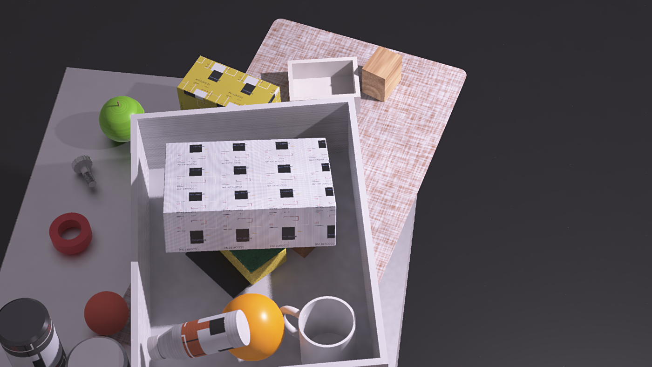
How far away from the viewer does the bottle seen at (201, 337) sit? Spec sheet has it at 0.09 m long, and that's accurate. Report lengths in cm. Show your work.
True span: about 9.0 cm, as given
Edge pixels: (148, 349), (248, 326)
Apparent span = sqrt((248 - 148)^2 + (349 - 326)^2) = 103 px
Focal length: about 1260 px
Distance from the camera = focal length * true span / apparent span = 1260 * 9.0 / 103 = 110.1 cm
